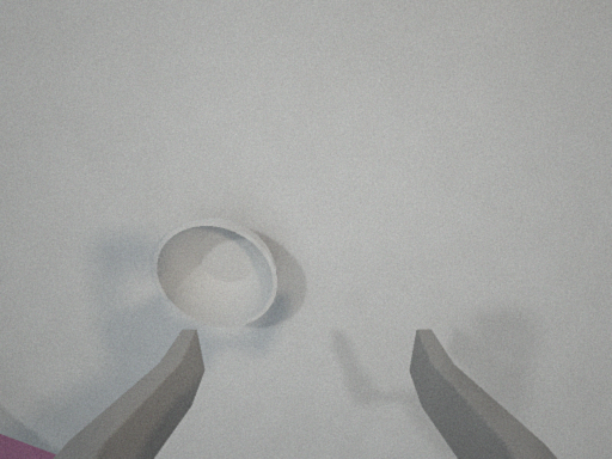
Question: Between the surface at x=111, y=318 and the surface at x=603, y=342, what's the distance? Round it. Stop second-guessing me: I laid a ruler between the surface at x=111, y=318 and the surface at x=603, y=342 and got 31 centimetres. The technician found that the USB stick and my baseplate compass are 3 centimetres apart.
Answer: It comes to 31 centimetres.

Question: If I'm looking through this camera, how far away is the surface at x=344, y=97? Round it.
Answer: 14 centimetres from the camera.

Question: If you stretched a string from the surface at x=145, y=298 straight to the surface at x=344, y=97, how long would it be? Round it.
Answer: It comes to 17 centimetres.

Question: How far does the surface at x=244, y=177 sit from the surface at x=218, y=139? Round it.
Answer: I get 2 centimetres.

